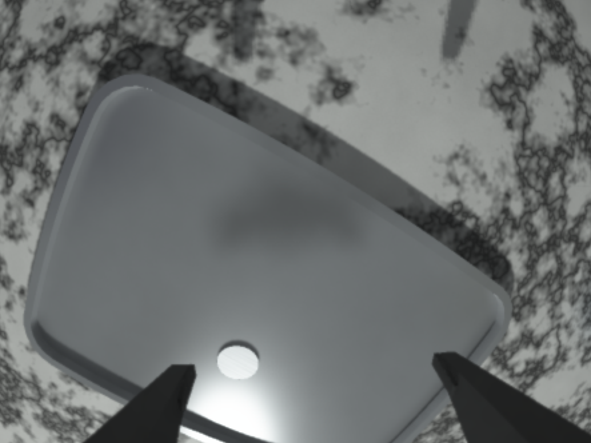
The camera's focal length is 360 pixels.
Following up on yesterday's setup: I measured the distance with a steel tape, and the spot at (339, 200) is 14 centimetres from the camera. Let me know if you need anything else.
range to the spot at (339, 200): 14 centimetres.
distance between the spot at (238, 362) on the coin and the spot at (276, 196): 7.7 centimetres.
